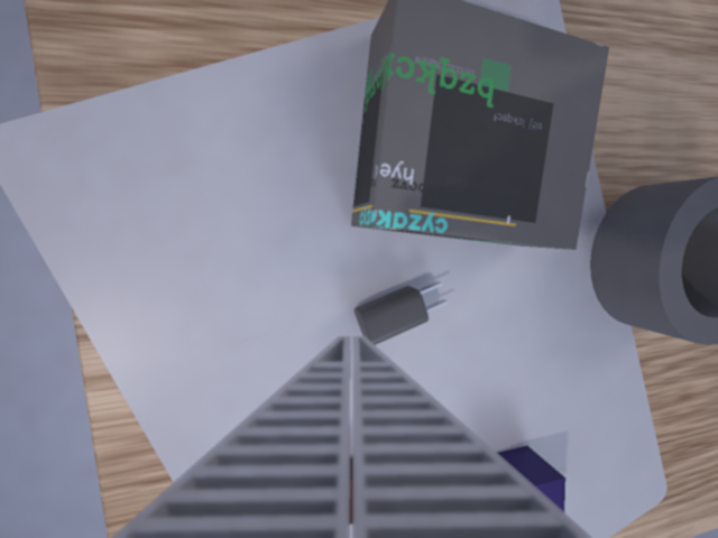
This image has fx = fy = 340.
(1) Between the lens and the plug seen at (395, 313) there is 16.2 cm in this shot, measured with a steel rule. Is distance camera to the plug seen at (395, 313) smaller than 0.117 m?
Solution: Nope.
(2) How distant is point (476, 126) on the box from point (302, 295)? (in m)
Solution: 0.109
